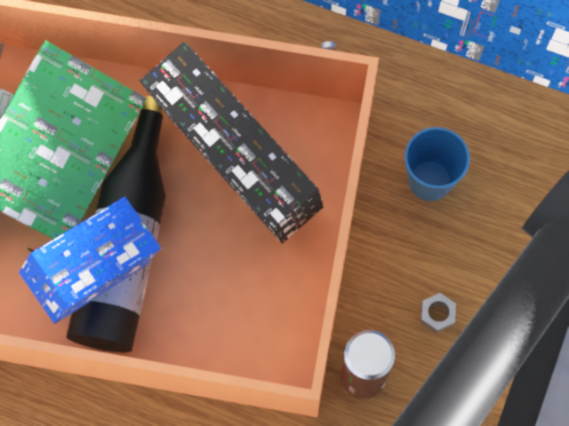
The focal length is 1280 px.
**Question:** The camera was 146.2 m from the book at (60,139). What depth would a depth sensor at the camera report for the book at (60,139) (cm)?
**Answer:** That 146.2 m doesn't fit this picture. I'd estimate 146.2 centimetres.

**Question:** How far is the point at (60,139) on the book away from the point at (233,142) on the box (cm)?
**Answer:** I get 22.7 centimetres.

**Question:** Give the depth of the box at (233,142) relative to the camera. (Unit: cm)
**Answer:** 135.7 centimetres from the camera.

